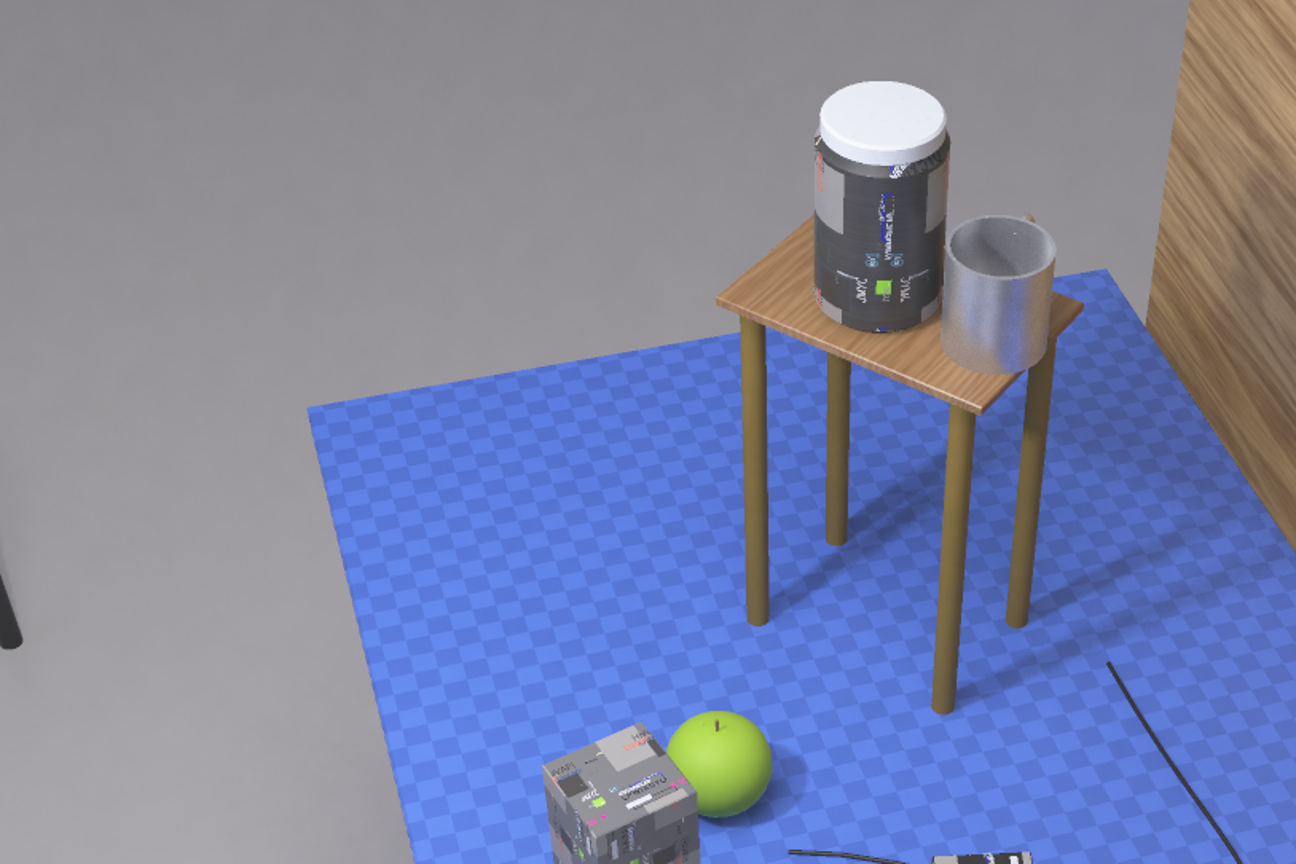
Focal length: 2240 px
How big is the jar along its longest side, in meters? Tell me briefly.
The true length of the jar, not its pixel size, is 0.16 meters.
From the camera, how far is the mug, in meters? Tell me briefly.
The mug sits 1.46 meters from the camera.
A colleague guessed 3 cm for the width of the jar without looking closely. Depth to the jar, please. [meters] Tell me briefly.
The distance from the camera to the jar is 1.45 meters.
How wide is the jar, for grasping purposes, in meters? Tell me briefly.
The jar measures 0.09 meters across.
